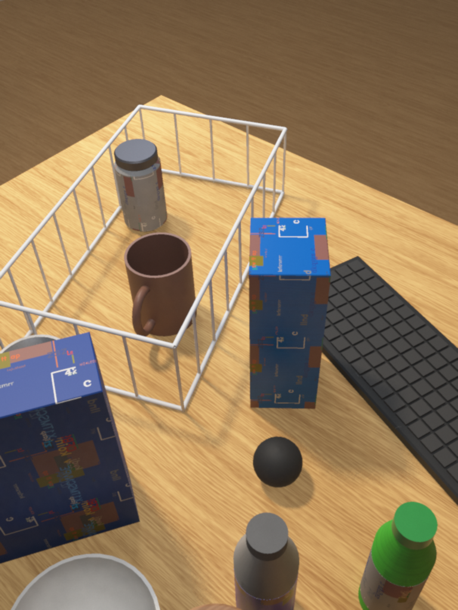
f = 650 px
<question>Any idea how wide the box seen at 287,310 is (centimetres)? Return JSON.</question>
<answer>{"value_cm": 7}</answer>
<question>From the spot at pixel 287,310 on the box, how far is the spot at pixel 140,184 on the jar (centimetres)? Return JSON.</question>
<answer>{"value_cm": 35}</answer>
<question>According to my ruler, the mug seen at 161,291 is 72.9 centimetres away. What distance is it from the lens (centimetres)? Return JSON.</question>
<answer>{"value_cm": 72.9}</answer>
